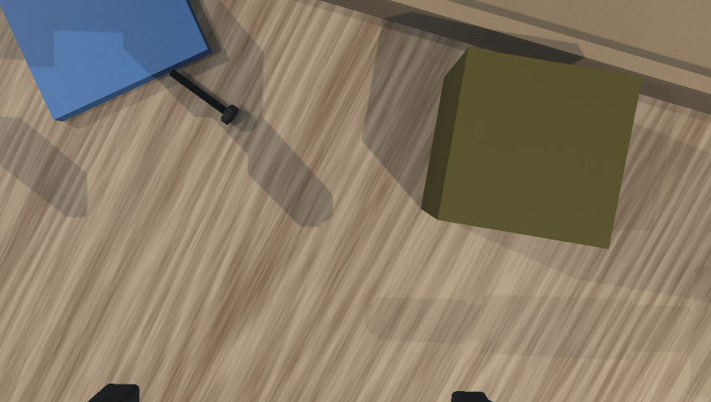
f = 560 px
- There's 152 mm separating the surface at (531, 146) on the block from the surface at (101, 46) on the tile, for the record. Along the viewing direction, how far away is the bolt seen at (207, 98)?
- about 204 mm
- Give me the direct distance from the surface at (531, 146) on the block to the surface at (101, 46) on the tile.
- 152 mm
